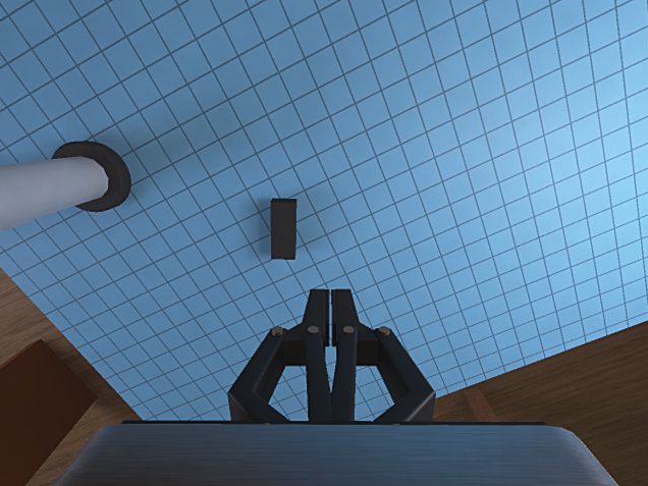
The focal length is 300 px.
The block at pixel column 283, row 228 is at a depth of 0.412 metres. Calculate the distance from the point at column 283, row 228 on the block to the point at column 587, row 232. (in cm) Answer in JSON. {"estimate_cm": 45.1}
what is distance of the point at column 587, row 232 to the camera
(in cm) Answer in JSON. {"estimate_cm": 45.5}
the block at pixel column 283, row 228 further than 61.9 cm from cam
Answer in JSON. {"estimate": false}
